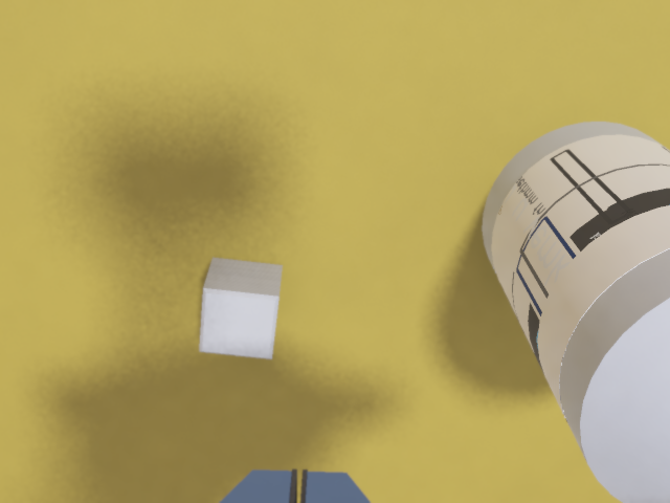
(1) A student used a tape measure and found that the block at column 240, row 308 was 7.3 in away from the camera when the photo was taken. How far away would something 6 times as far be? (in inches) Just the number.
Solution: 43.8
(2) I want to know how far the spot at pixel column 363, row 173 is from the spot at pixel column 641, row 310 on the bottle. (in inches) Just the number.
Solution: 3.6
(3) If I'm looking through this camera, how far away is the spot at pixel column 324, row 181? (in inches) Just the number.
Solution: 7.5
